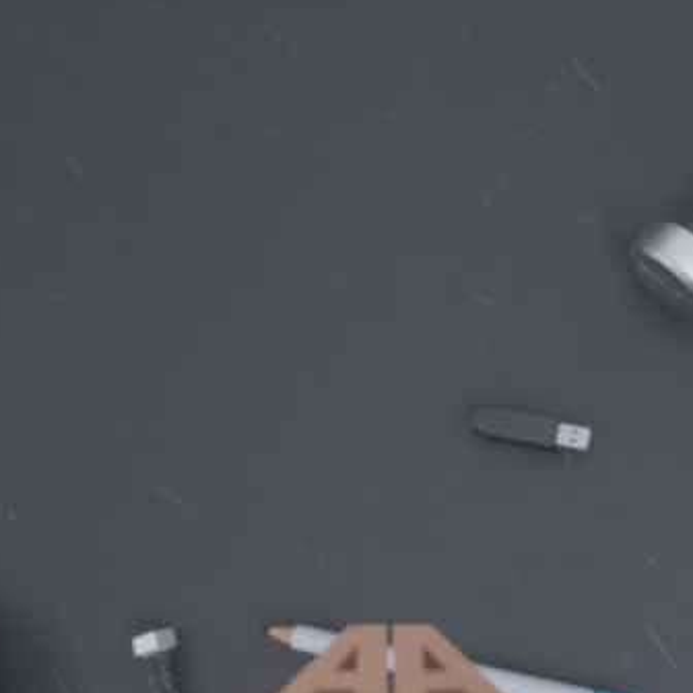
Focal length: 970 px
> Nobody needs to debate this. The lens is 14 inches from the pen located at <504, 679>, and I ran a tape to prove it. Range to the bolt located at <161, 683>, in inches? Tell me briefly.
15.2 inches from the camera.
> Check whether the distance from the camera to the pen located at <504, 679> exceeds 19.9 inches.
No
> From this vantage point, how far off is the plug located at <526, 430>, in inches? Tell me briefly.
Depth: 14.9 inches.
